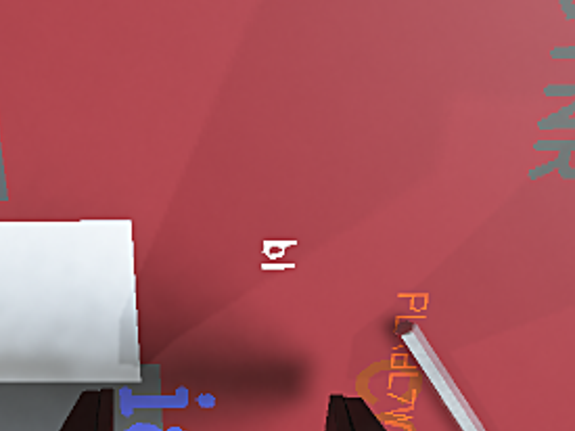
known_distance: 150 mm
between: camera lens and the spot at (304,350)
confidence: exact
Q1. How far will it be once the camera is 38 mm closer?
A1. 112 mm.

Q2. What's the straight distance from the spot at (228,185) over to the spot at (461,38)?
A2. 40 mm.

